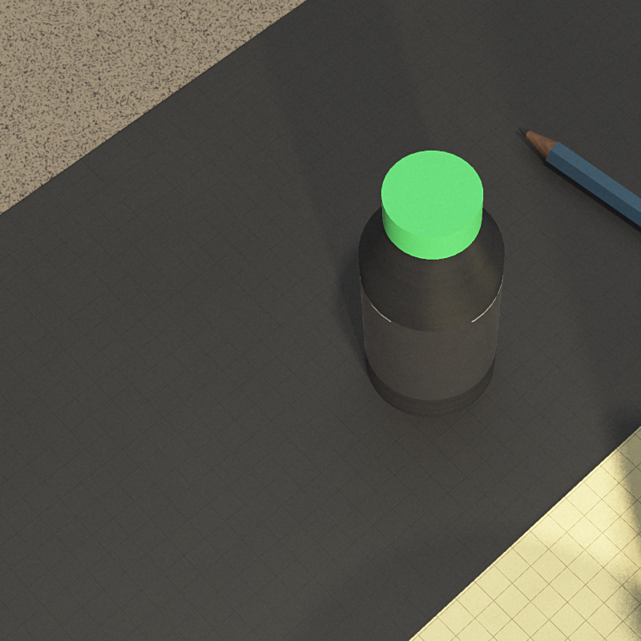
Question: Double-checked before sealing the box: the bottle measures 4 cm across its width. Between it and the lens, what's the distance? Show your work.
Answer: Real size = 4.0 cm (from the question)
Endpoints: (360, 284), (501, 284)
Size in the image = 501 - 360 = 141 px
Focal length ≈ 1620 px
Depth = focal length · real size / size in the image = 1620 · 4.0 / 141 = 46.0 cm
